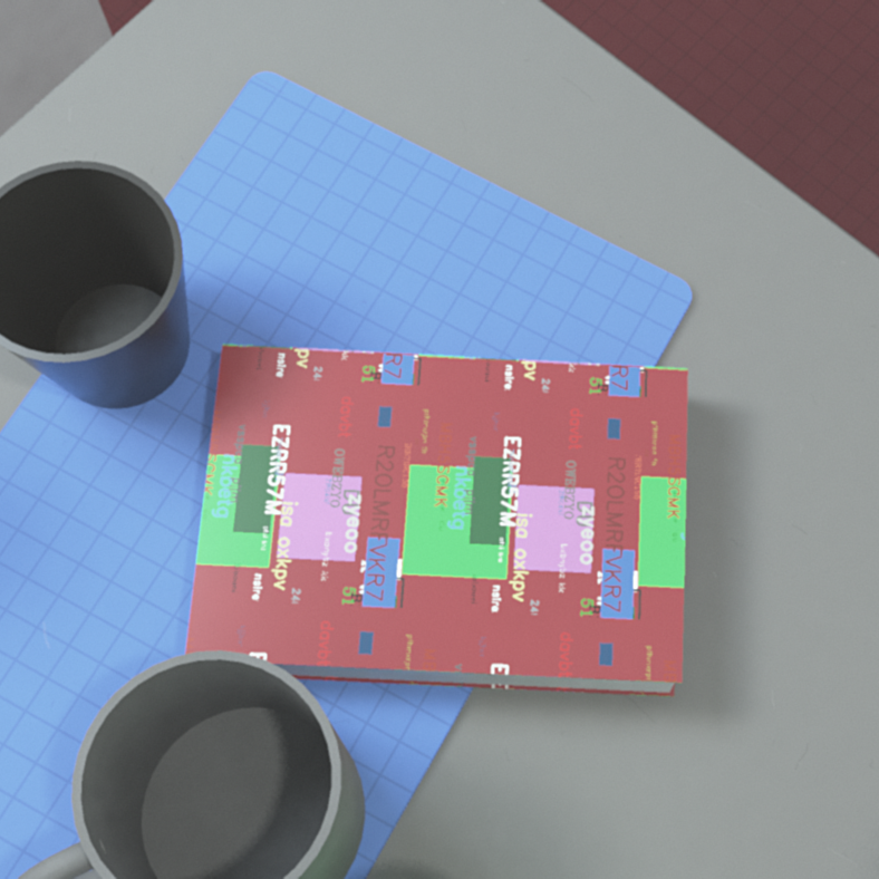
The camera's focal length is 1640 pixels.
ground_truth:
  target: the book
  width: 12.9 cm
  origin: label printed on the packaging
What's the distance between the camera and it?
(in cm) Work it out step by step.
Real size: about 12.9 cm (your figure)
Edge pixels: (432, 685), (450, 356)
Size in pixels = sqrt((450 - 432)^2 + (685 - 356)^2) = 329 px
Depth = focal length * real size / size in pixels = 1640 * 12.9 / 329 = 64.3 cm
